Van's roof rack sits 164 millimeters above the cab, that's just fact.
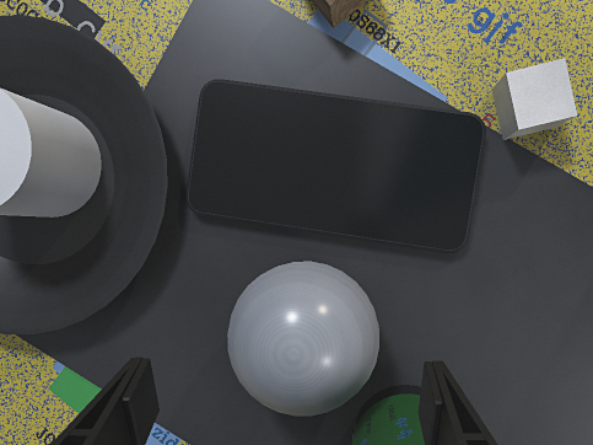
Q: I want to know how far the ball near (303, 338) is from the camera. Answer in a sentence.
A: The depth of the ball near (303, 338) is 196 millimeters.
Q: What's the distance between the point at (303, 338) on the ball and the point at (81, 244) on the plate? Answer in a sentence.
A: The segment joining the point at (303, 338) on the ball and the point at (81, 244) on the plate has a length of 149 millimeters.
